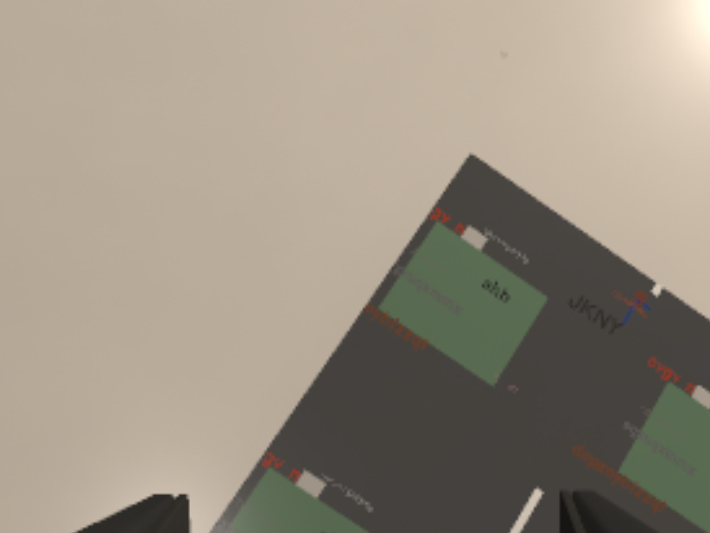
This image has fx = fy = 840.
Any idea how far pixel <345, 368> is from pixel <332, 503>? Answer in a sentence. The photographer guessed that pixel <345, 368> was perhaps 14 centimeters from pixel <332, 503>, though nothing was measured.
Taking depth into account, pixel <345, 368> and pixel <332, 503> are 4.2 centimeters apart.
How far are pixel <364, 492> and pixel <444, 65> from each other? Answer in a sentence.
Pixel <364, 492> and pixel <444, 65> are 15.3 centimeters apart.
